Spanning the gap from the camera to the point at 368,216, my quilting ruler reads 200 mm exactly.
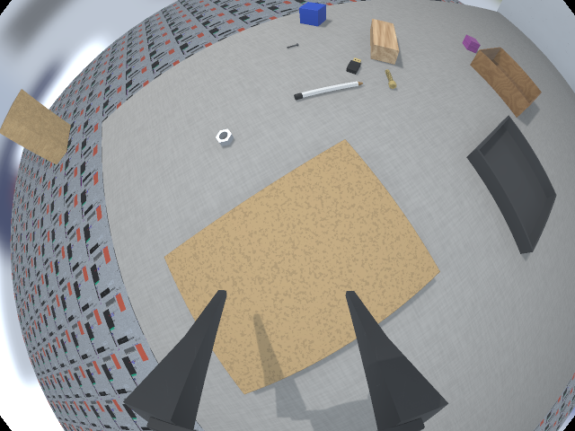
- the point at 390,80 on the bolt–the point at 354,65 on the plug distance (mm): 59
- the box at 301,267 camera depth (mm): 196
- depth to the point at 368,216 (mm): 200
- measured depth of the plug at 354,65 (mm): 270
